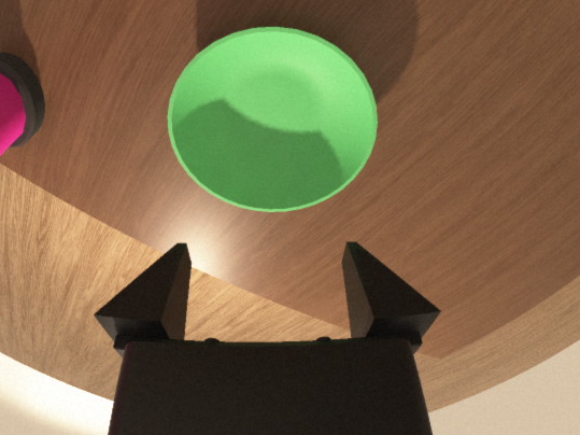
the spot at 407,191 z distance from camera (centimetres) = 29.9
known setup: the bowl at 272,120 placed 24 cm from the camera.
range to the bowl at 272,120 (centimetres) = 24
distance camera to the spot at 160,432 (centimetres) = 6.7
